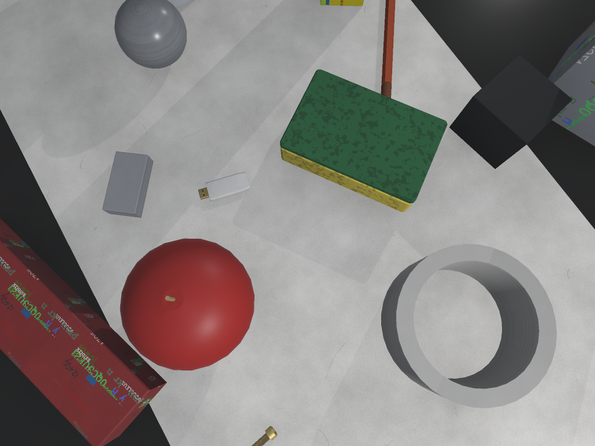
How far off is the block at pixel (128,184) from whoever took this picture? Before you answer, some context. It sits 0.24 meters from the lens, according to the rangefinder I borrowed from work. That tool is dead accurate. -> 0.24 meters
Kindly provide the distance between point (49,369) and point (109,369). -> around 0.028 meters
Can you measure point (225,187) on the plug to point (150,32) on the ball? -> around 0.093 meters
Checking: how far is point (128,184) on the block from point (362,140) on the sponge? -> around 0.133 meters
